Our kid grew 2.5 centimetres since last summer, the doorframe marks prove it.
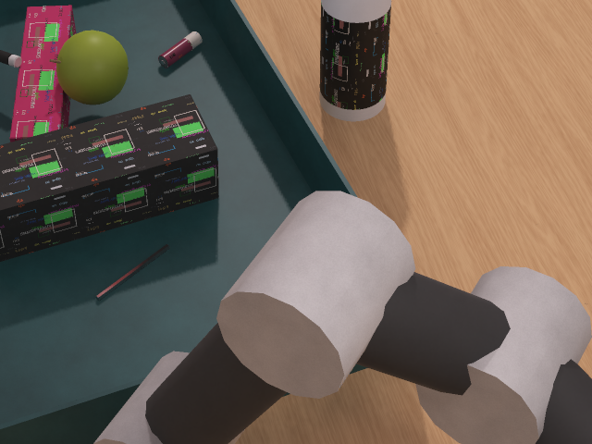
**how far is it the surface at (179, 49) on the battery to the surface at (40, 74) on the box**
14.6 centimetres.

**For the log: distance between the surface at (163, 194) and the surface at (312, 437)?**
26.9 centimetres.

